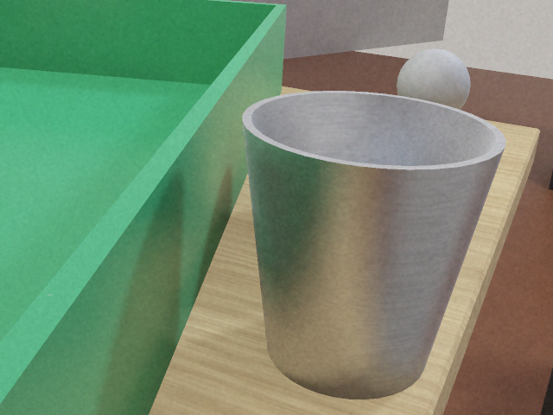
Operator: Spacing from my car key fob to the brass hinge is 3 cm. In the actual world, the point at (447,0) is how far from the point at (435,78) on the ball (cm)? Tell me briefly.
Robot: Around 509.6 cm.
